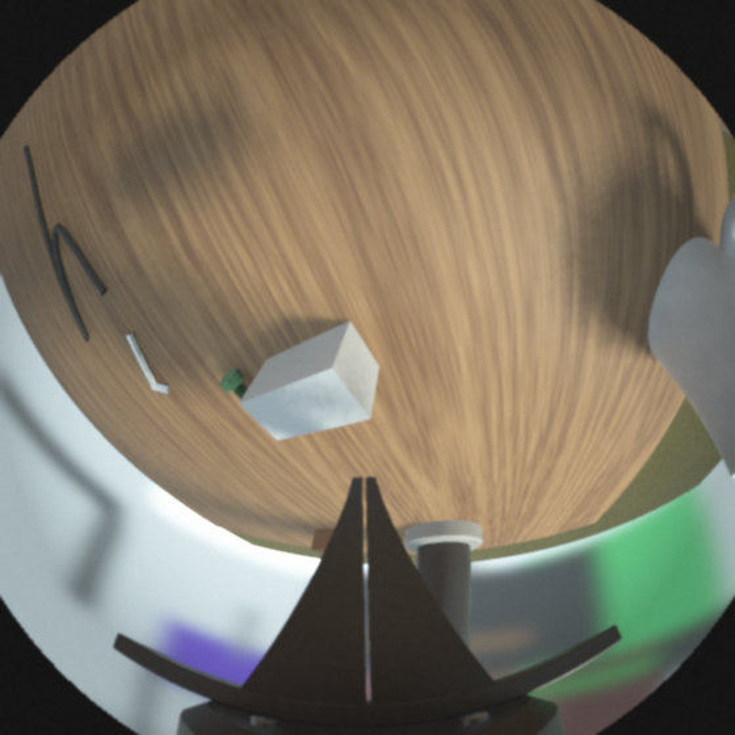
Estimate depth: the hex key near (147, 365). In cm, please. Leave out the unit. 14.8
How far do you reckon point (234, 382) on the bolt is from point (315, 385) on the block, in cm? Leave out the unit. 6.5
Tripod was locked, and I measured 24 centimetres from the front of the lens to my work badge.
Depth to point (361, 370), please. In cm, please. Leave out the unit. 10.5
